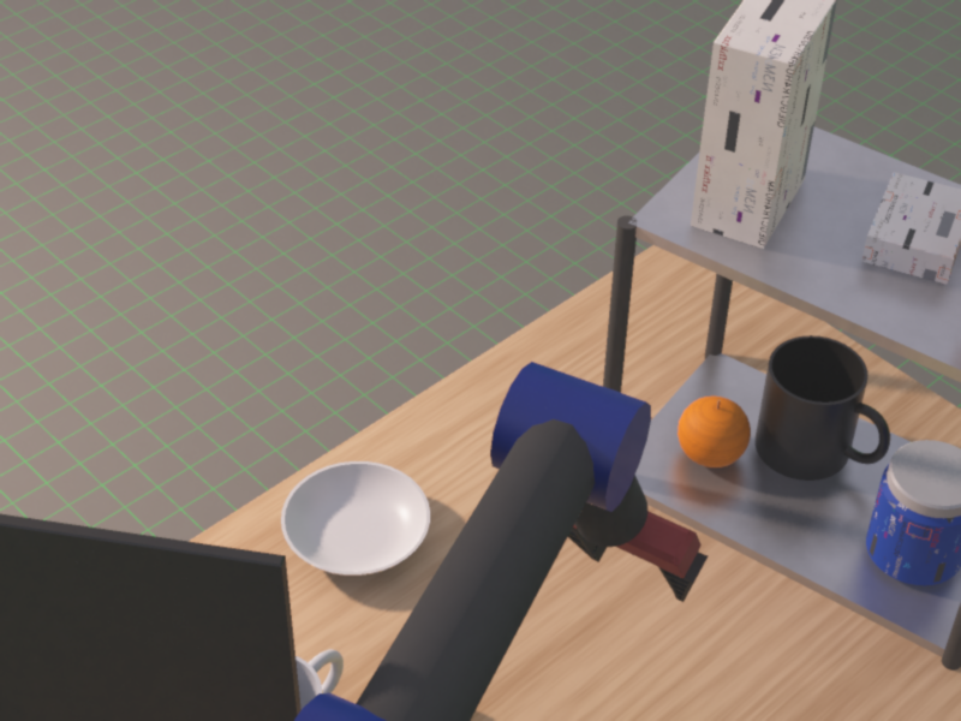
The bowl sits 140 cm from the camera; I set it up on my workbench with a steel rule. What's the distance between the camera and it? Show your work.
Distance = 140.0 cm (your figure)
Answer: 140.0 cm
